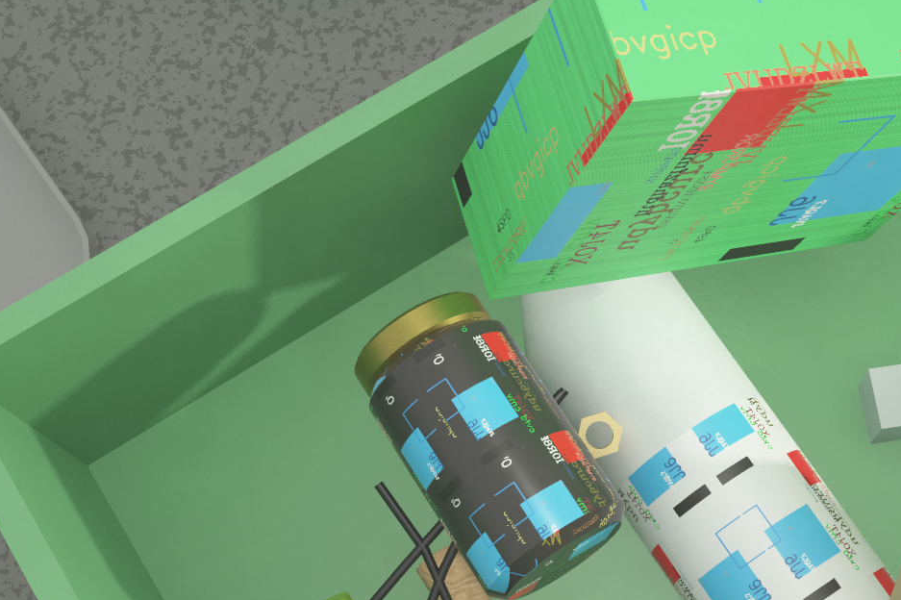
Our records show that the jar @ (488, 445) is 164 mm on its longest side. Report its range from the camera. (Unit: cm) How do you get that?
Real size = 16.4 cm, as given
Edge pixels: (400, 315), (570, 570)
Apparent size = sqrt((570 - 400)**2 + (570 - 315)**2) = 306 px
Focal length ~ 1470 px
Distance = focal length * real size / apparent size = 1470 * 16.4 / 306 = 78.8 cm
